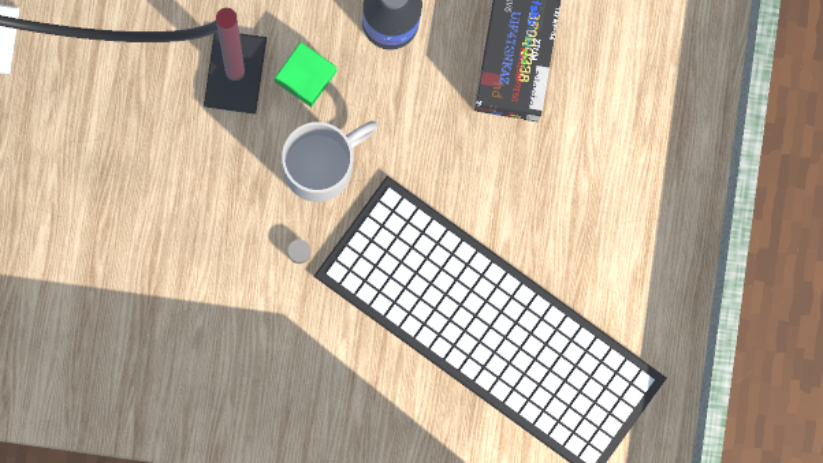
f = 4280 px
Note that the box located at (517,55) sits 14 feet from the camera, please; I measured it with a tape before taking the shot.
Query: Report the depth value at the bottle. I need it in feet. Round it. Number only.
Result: 14
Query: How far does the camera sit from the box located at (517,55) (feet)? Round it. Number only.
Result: 14
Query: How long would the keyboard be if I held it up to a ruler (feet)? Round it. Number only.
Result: 1
